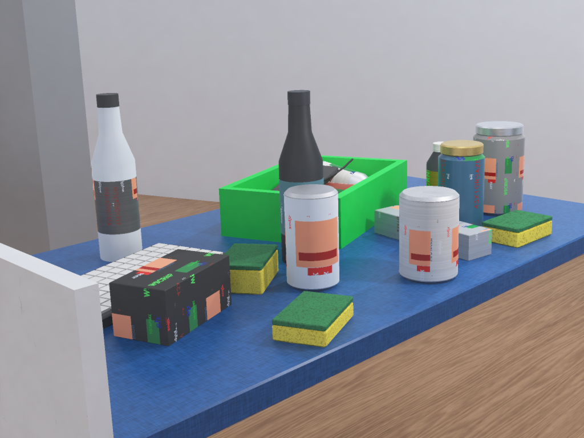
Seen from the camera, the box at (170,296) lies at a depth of 82.8 cm.
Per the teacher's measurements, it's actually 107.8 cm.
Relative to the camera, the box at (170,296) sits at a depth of 107.8 cm.
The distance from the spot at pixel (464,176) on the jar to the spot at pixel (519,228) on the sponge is 13.7 cm.
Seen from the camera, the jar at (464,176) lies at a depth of 148.8 cm.
